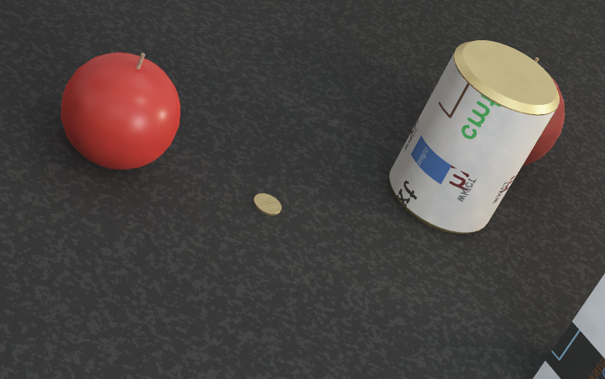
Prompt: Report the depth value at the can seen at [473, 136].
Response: 0.92 metres

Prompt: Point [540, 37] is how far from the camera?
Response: 1.245 metres

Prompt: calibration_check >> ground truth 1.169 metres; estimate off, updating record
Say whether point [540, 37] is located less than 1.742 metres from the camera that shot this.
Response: yes

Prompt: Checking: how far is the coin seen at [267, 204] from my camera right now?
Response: 0.857 metres

